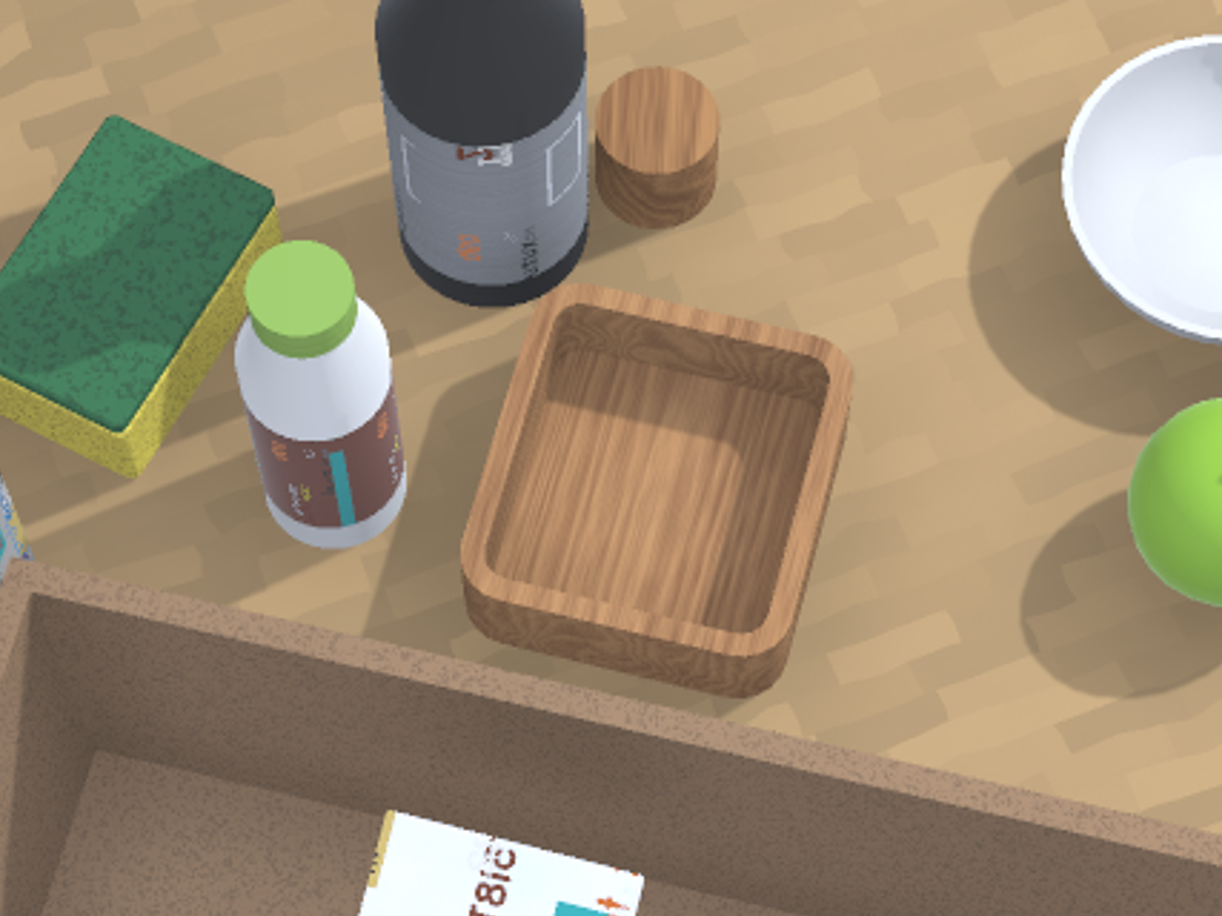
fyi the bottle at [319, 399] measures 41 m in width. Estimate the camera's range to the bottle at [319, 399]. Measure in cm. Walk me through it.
41 m can't be right, so I'll go by the picture.
Real size ≈ 4.1 cm
Edge pixels: (248, 409), (390, 378)
Apparent size = √((390 − 248)² + (409 − 378)²) = 145 px
Focal length ≈ 3290 px
Distance from the camera = focal length × real size ÷ apparent size = 3290 × 4.1 ÷ 145 = 93.0 cm
